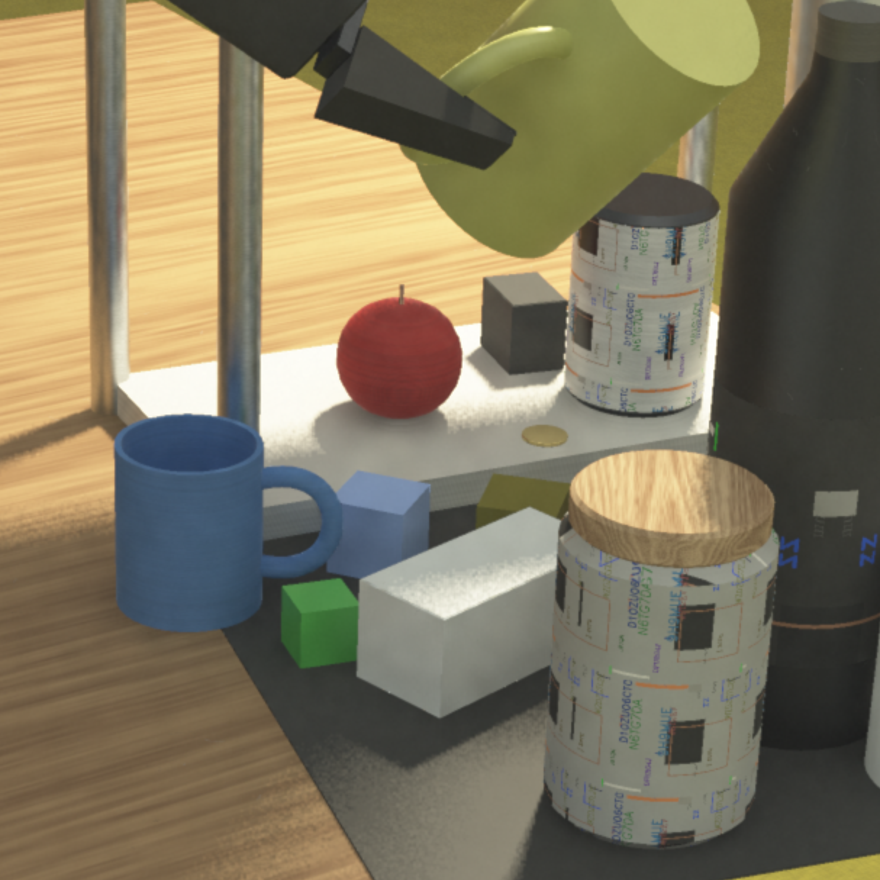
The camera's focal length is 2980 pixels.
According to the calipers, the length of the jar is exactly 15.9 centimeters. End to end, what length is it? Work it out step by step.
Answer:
Physical size ≈ 15.9 cm (given)
No estimate is needed, so the answer is 15.9 cm.
